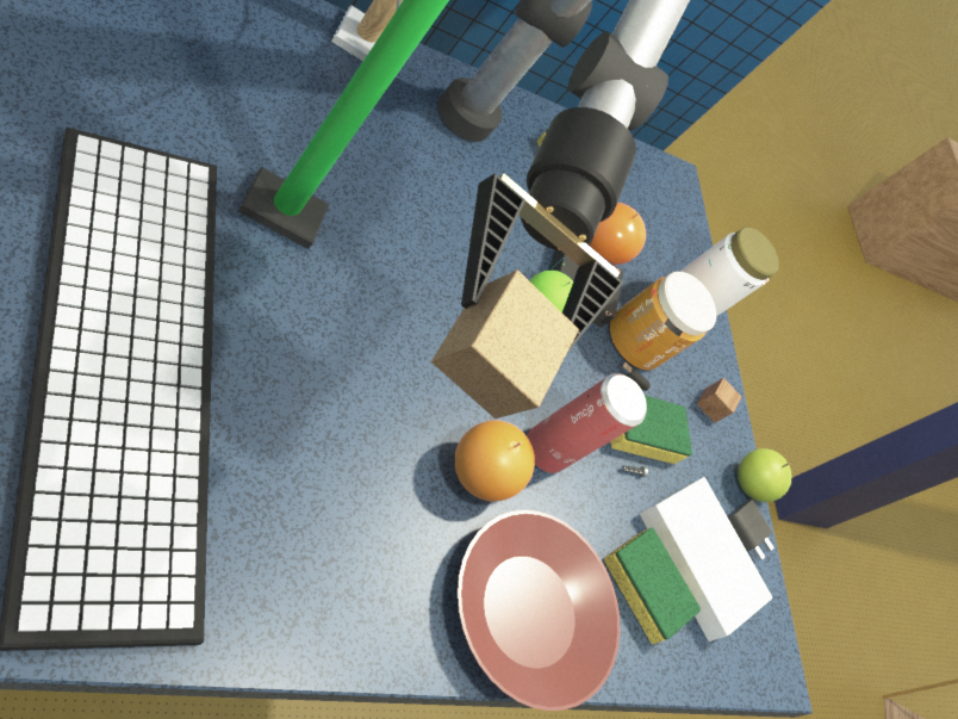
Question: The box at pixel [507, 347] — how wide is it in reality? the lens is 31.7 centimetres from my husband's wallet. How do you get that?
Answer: Distance from the camera ~ 61.2 cm
Endpoints: (466, 309), (550, 383)
Span in pixels = sqrt((550 - 466)**2 + (383 - 309)**2) = 112 px
Focal length ~ 910 px
Physical span = distance from the camera * span in pixels / focal length = 61.2 * 112 / 910 = 7.5 cm
